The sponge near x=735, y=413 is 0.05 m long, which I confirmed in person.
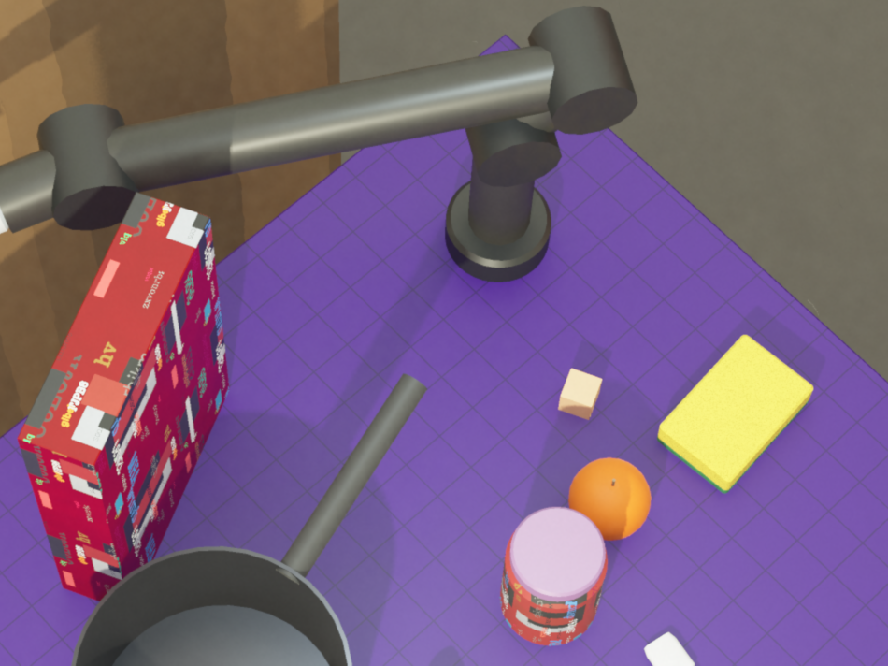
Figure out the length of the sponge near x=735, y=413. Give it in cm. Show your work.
Actual size: about 5.0 cm (from the question)
Answer: 5.0 cm
